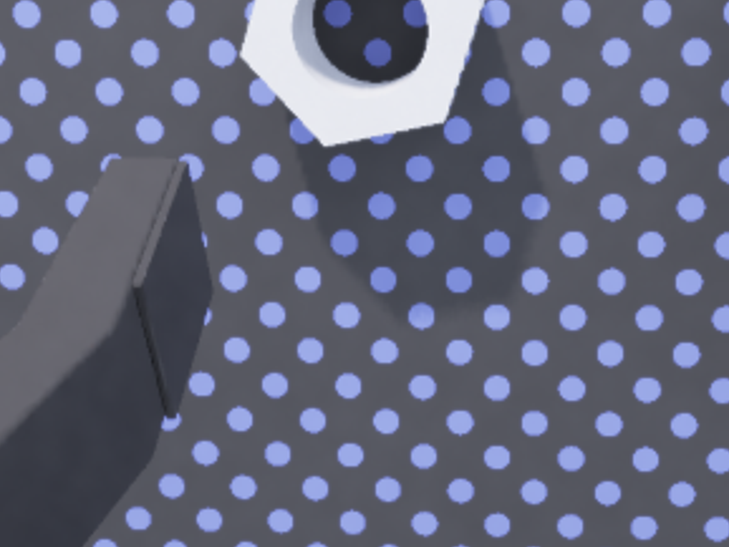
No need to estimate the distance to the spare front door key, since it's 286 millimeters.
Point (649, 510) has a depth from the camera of 245 millimeters.
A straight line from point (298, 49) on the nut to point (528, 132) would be 49 millimeters long.
